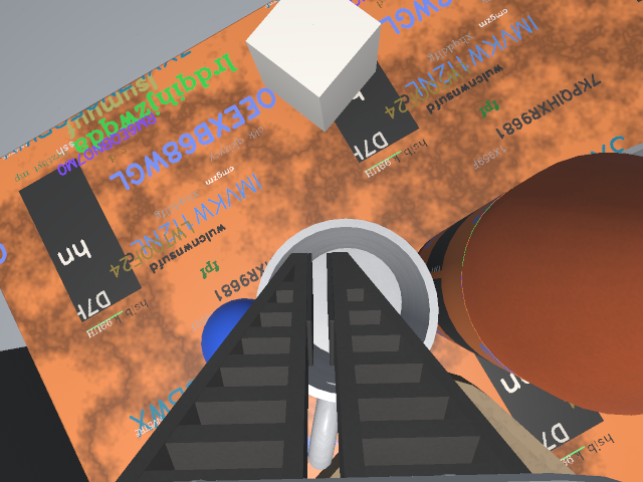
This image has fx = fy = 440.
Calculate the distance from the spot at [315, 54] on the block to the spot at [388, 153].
70 millimeters

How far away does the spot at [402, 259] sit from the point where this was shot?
178 millimeters

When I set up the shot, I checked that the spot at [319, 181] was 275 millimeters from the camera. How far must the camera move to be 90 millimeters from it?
185 millimeters

